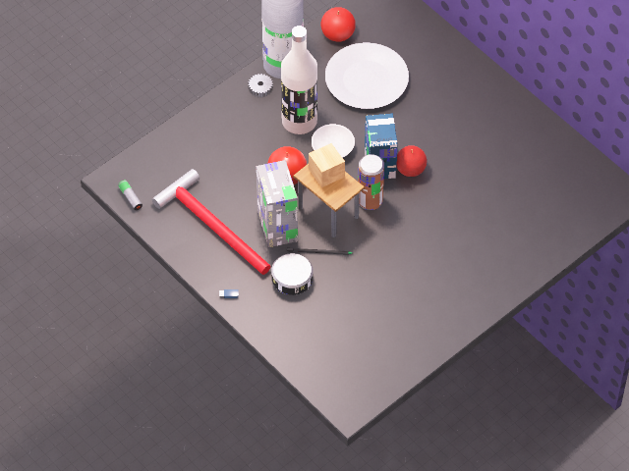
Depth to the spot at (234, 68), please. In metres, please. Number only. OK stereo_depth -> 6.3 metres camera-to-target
6.3
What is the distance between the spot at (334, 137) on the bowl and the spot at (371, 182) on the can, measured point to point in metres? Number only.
0.23
